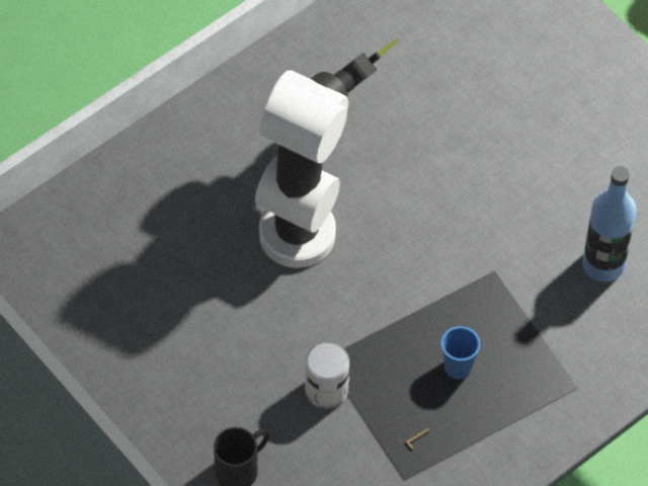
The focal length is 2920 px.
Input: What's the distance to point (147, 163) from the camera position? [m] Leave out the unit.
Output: 5.27
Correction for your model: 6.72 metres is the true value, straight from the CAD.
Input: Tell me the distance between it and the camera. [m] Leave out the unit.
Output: 6.72
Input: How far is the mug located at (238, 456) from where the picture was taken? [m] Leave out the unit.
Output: 6.34
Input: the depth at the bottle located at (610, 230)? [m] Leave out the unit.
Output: 6.38
